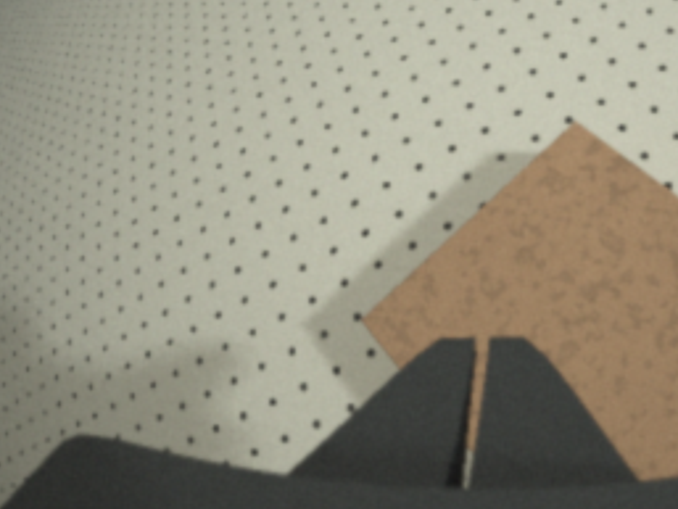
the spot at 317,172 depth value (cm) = 25.4
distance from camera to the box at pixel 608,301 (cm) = 15
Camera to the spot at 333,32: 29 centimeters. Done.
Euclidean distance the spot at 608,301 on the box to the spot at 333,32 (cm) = 21.2
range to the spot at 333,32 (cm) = 29
